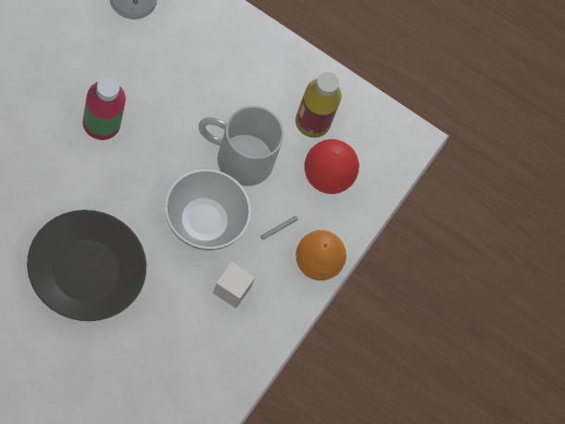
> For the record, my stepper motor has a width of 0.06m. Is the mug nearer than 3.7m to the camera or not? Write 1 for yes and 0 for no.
1
